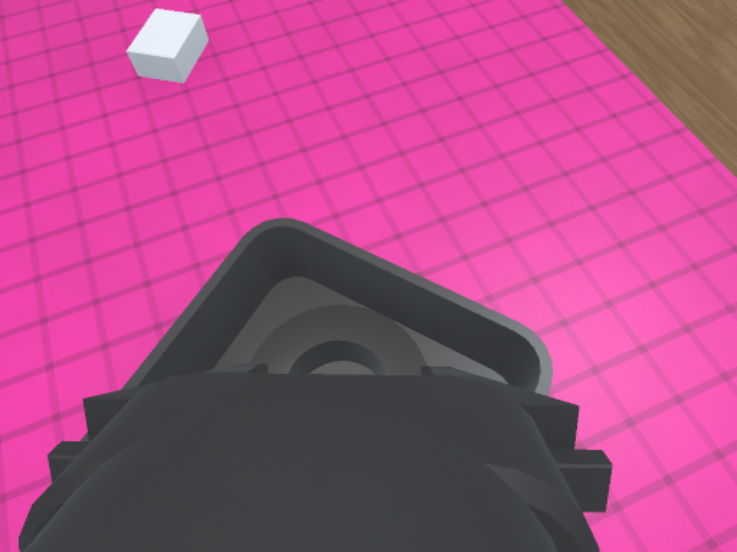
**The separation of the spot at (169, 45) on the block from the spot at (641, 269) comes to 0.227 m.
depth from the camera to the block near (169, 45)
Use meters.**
0.245

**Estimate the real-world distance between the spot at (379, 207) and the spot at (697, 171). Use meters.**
0.135

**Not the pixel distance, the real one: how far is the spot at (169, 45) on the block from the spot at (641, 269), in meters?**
0.227

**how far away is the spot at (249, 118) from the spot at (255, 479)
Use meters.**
0.218

